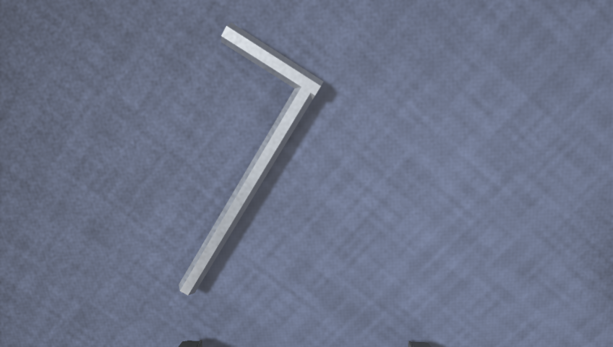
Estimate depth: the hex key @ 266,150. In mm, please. 109 mm
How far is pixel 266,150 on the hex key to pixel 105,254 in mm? 70 mm
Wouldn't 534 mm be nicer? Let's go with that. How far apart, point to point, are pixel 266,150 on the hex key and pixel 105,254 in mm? 70 mm
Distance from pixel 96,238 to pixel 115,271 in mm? 13 mm
